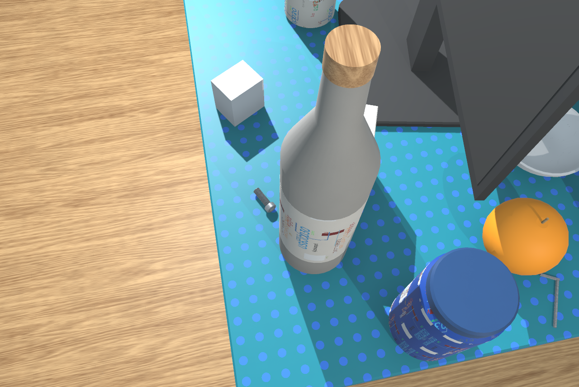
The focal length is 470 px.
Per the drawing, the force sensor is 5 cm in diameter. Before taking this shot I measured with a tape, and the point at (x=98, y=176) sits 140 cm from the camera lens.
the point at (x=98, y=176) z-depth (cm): 140
